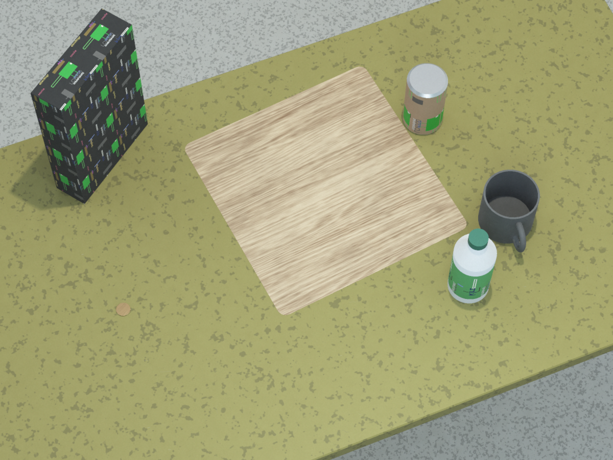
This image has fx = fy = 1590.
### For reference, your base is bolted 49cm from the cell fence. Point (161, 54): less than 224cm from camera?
no

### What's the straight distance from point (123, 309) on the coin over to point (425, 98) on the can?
My estimate is 58cm.

